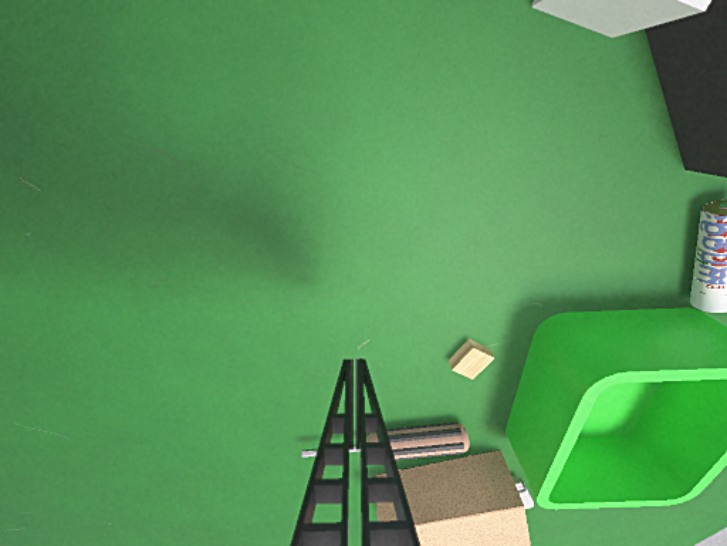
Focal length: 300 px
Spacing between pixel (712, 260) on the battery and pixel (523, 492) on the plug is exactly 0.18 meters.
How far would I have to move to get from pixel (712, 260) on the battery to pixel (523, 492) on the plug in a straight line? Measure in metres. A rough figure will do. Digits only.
0.18
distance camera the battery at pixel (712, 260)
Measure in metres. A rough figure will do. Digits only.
0.12
